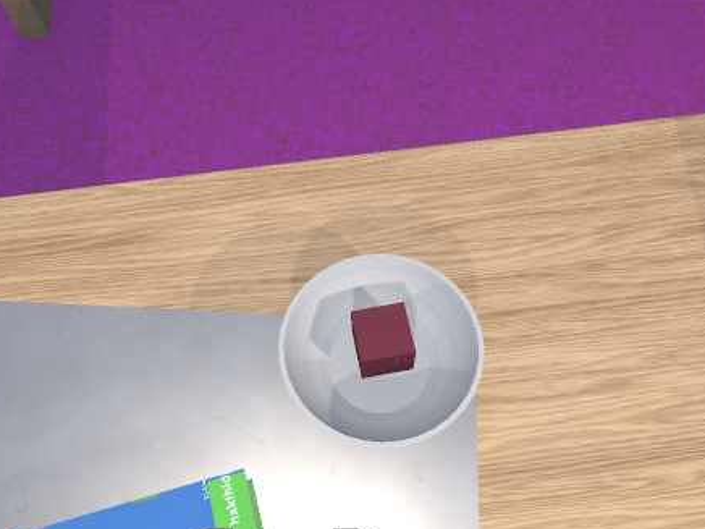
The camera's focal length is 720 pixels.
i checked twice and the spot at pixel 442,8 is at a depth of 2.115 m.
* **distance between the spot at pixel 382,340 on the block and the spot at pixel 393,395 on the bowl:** 0.047 m.
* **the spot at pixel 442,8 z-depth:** 2.115 m.
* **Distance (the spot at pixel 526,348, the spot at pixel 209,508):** 0.255 m.
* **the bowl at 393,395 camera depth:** 0.524 m.
